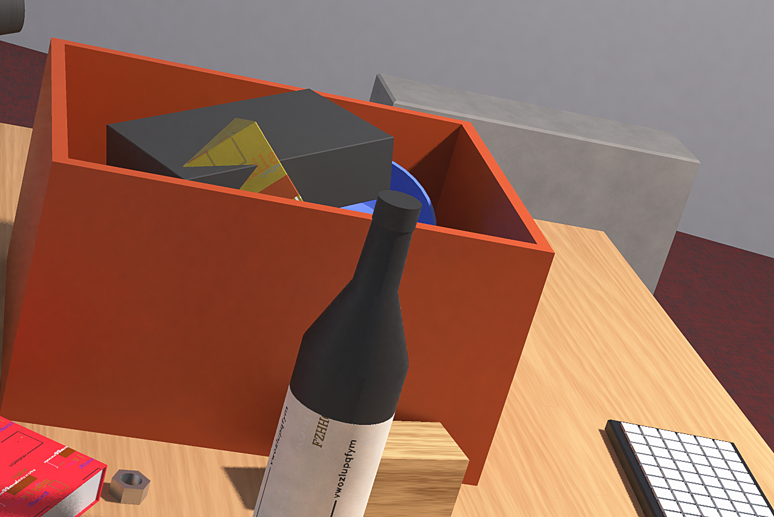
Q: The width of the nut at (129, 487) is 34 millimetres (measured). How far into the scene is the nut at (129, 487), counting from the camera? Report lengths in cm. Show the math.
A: Physical size = 3.4 cm (given)
Edges: (110, 482), (147, 491)
Size in pixels = √((147 − 110)² + (491 − 482)²) = 38 px
Focal length ≈ 1680 px
Depth = focal length × physical size / size in pixels = 1680 × 3.4 / 38 = 150.3 cm
